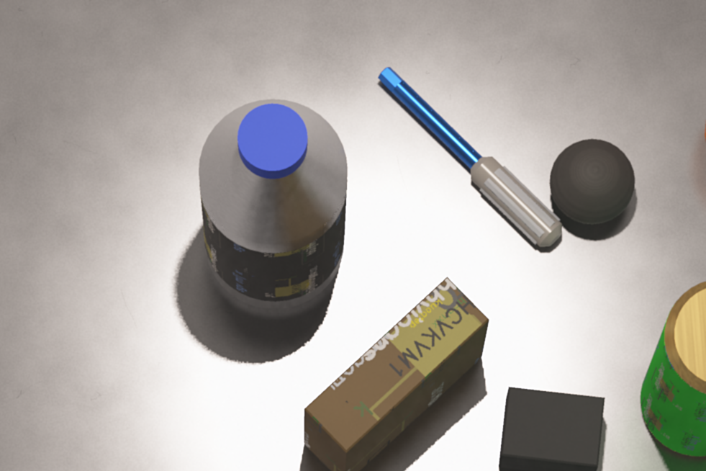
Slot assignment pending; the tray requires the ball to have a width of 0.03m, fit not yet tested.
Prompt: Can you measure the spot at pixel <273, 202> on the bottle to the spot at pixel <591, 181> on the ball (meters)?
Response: Approximately 0.18m.

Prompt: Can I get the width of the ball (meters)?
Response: 0.04m

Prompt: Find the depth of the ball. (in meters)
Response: Maybe 1.84m.

